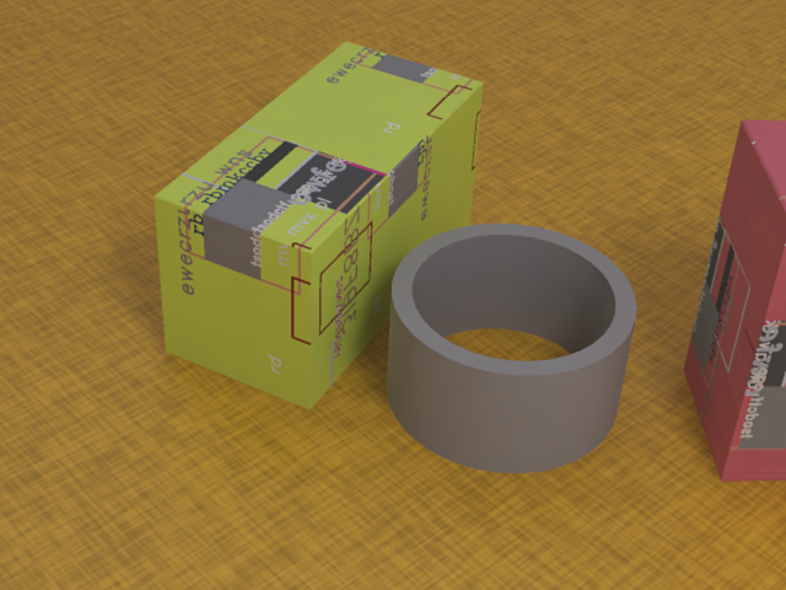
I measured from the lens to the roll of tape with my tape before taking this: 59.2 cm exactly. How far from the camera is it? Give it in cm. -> 59.2 cm.
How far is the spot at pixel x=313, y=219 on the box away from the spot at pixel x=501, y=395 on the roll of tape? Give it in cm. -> Approx. 11.3 cm.
